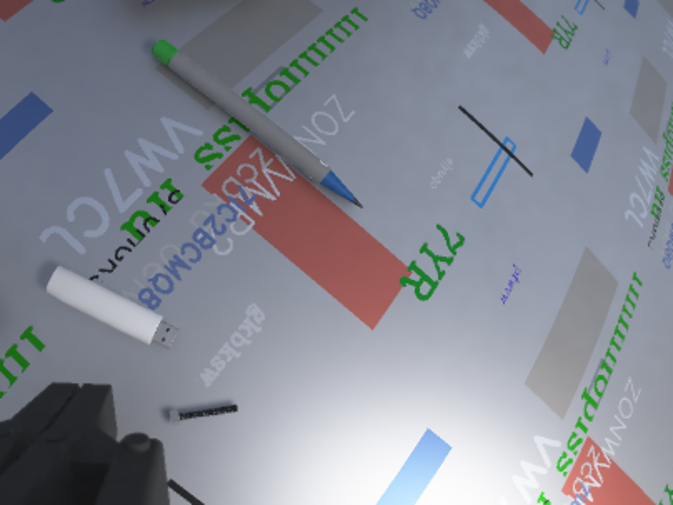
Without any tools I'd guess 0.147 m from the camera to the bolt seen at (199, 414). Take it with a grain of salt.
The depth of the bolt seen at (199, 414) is 0.162 m.
